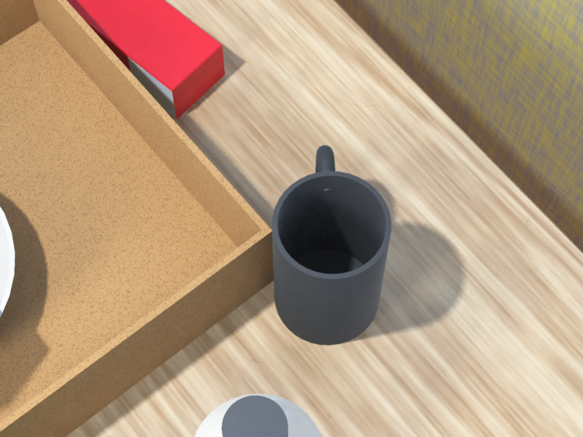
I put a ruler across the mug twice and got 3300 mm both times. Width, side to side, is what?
That 3300 mm doesn't fit this picture. I'd estimate 64 mm.
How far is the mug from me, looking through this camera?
about 793 mm
